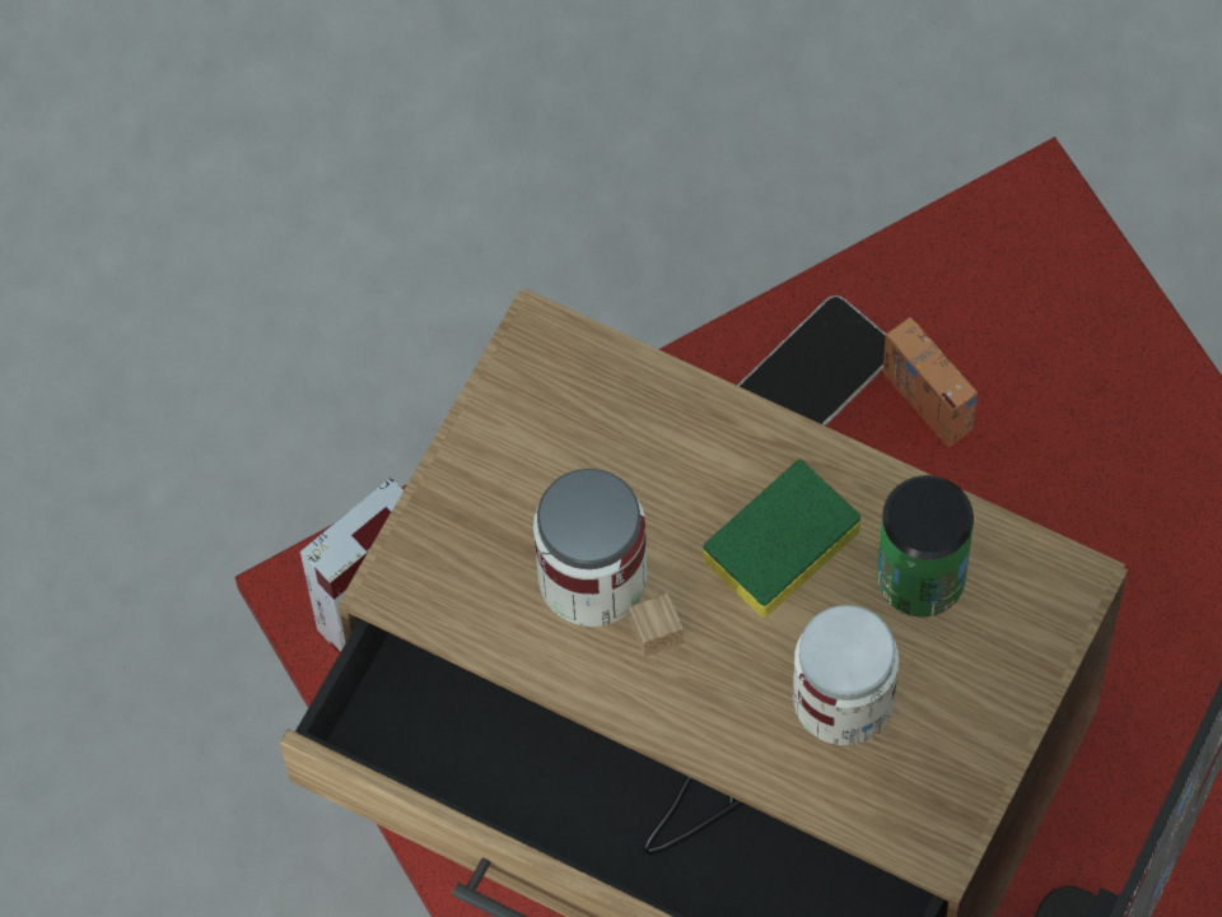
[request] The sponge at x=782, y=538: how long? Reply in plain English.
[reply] I'd put the sponge at x=782, y=538 at 0.11 m.
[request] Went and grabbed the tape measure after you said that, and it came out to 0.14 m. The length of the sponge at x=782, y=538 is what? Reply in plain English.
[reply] The stated value is 0.14 m.
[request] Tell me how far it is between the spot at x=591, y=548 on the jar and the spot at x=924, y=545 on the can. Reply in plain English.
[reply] 0.32 m
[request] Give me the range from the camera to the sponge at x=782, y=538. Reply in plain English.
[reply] The camera is 4.48 m from the sponge at x=782, y=538.
